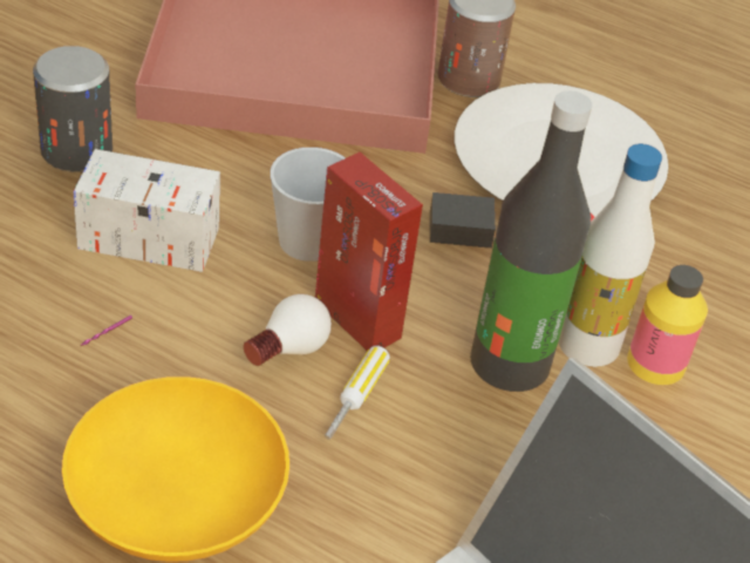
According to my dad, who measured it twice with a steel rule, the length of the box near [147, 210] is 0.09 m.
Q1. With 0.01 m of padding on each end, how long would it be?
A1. It works out to 0.11 m.

